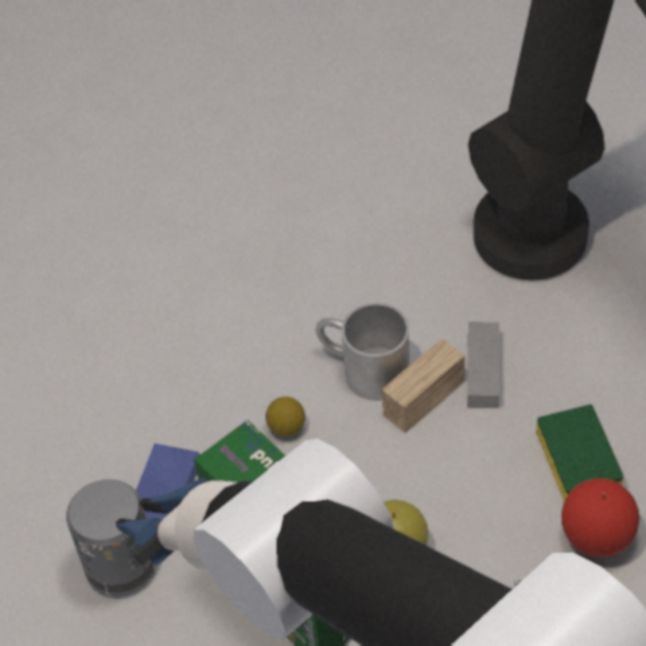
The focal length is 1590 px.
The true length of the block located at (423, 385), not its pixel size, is 0.11m.
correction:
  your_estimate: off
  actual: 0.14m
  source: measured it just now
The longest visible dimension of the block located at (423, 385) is 0.14m.
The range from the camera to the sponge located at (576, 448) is 2.17m.
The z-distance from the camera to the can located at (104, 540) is 1.98m.
